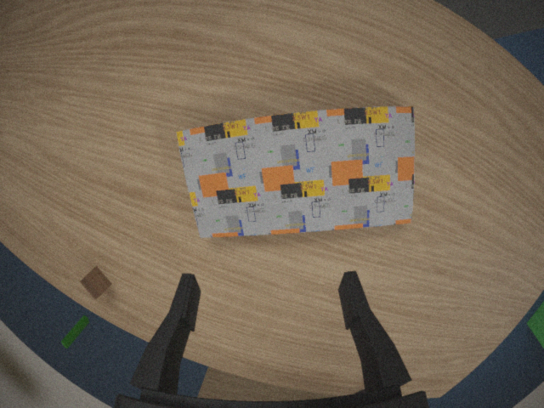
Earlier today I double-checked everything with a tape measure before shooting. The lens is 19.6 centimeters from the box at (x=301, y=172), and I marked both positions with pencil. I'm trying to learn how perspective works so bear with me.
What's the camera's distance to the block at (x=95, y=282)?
28.5 centimeters.
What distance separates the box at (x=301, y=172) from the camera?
19.6 centimeters.
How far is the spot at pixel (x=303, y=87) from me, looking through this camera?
19.1 centimeters.
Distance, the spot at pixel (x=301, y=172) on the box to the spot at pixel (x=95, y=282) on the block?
31.6 centimeters.
